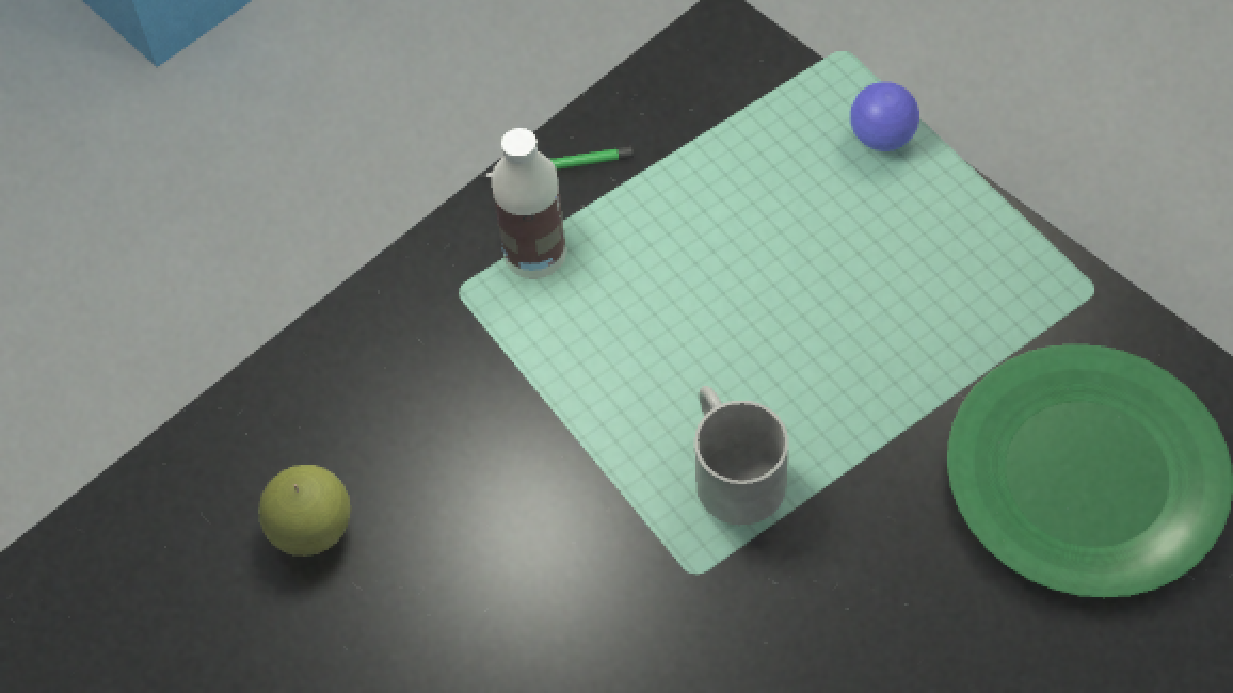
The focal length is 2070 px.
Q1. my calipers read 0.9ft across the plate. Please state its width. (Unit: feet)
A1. 0.9ft

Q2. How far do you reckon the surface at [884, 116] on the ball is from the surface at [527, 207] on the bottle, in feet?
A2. Approximately 1.3ft

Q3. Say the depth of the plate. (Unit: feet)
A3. Approximately 6.6ft

